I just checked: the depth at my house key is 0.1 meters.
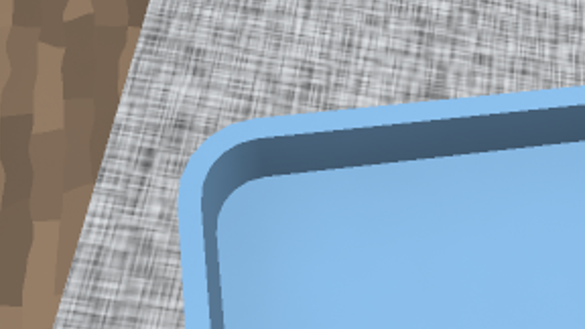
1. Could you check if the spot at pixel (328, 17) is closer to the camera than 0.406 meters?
yes
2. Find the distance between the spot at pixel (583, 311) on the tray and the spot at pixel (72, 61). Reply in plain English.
Around 0.213 meters.
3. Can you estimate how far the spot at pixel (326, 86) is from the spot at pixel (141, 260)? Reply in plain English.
The distance is about 0.094 meters.
